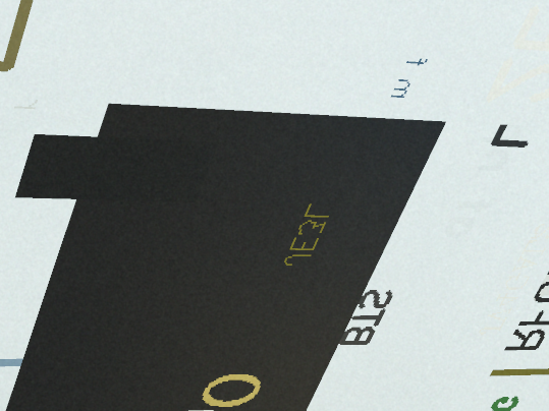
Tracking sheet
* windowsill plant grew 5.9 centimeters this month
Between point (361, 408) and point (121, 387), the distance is 3.8 centimeters.
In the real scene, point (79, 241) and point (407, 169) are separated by 4.1 centimeters, point to point.
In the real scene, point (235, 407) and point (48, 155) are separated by 5.6 centimeters, point to point.
